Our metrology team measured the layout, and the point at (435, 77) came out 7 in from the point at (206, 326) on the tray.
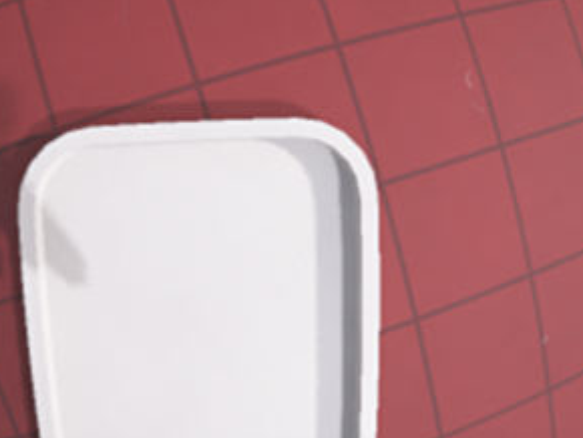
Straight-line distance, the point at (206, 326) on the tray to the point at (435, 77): 7 in.
